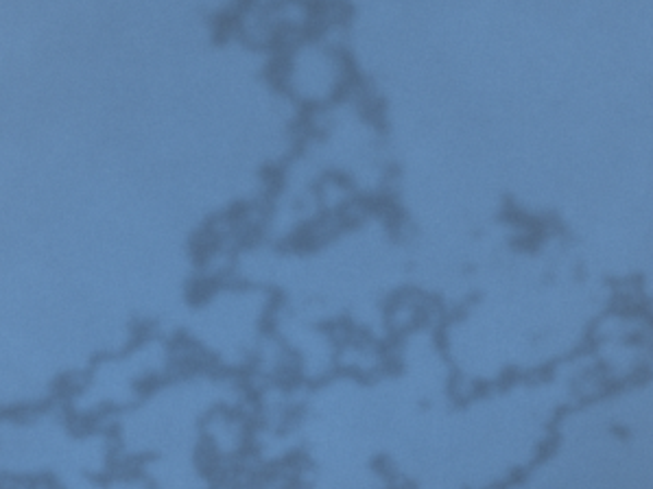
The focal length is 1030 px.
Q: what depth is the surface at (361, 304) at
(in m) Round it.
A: 0.1 m
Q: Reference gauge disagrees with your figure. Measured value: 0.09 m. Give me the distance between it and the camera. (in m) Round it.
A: 0.09 m
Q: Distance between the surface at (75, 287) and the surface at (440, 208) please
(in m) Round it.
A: 0.03 m
